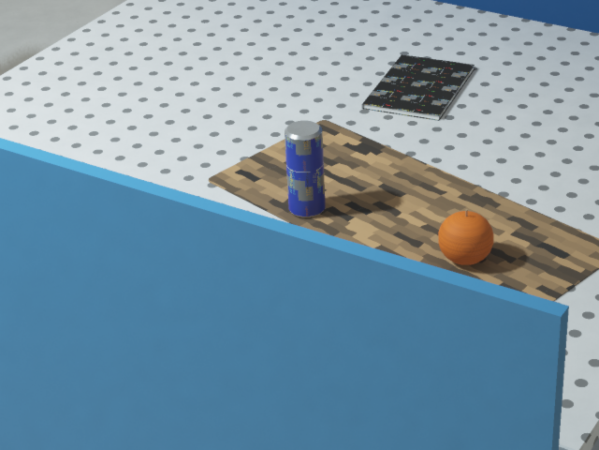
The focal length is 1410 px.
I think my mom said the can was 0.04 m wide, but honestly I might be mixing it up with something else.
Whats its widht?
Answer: 0.05 m
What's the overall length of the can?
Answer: Somewhere around 0.14 m.
